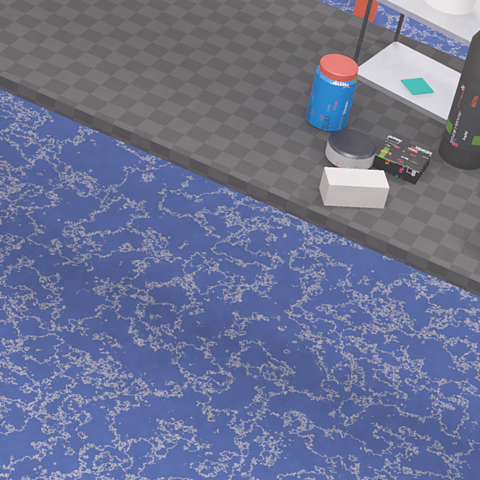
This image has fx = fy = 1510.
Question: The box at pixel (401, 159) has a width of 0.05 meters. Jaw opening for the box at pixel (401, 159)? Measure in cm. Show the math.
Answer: Physical size = 5.0 cm (as stated)
No estimate is needed, so the answer is 5.0 cm.
